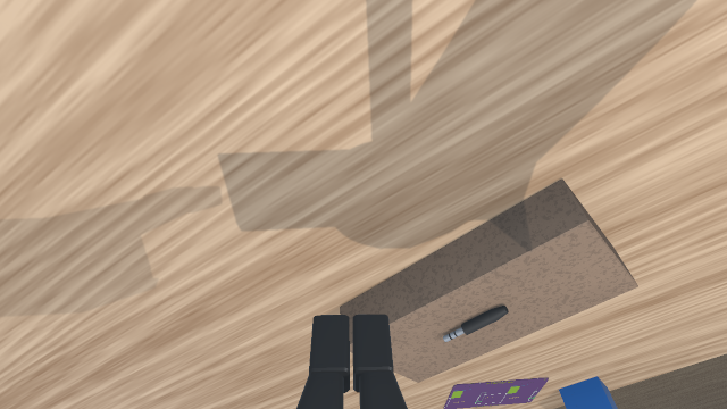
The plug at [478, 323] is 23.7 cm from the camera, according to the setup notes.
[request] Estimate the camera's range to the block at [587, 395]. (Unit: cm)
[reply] About 39 cm.
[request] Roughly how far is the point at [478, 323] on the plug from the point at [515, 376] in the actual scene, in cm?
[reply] About 17.7 cm.
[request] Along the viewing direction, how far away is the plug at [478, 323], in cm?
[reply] 23.7 cm.
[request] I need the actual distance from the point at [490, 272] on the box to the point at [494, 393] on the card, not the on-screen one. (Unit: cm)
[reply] About 23.6 cm.
